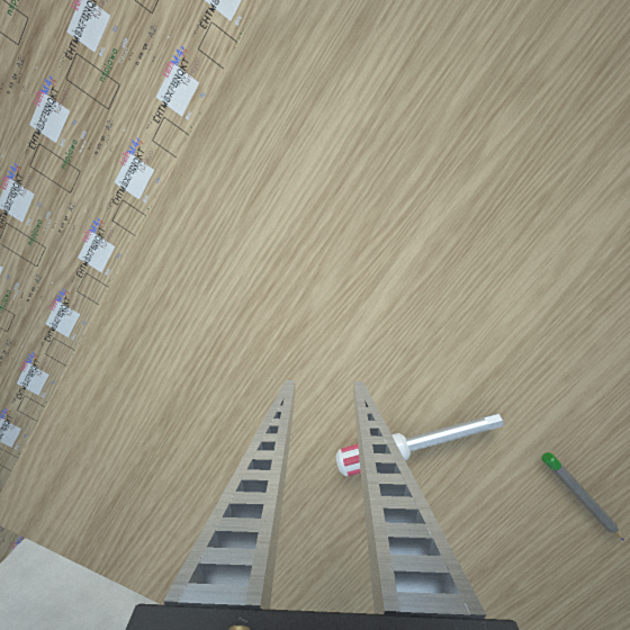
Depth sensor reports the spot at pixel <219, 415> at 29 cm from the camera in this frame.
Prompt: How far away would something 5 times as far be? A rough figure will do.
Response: 145 cm

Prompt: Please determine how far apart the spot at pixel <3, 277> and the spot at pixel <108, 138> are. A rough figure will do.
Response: around 65 cm

